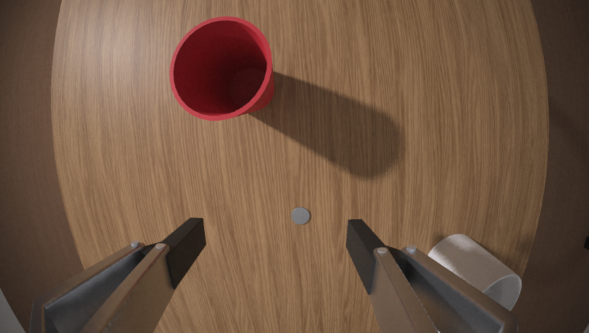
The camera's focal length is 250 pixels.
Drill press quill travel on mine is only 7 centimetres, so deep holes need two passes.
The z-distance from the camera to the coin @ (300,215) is 26 centimetres.
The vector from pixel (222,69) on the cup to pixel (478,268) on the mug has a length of 32 centimetres.
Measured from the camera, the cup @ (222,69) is 20 centimetres away.
